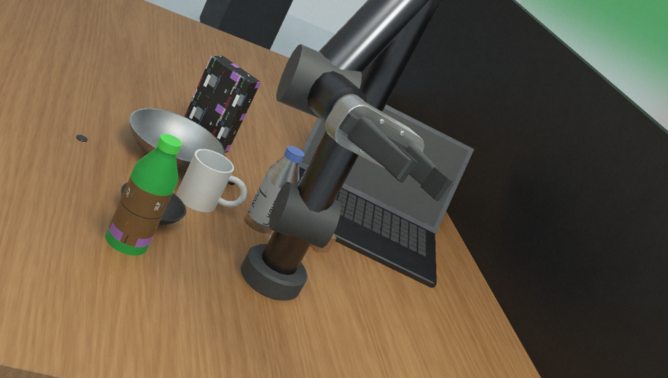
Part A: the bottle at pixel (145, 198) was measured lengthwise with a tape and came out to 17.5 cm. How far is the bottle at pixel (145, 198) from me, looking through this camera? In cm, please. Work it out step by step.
Real size ~ 17.5 cm (from the question)
Edge pixels: (121, 252), (173, 135)
Size in the image = sqrt((173 - 121)**2 + (252 - 135)**2) = 128 px
Focal length ~ 850 px
Distance from the camera = focal length * real size / size in the image = 850 * 17.5 / 128 = 116.2 cm
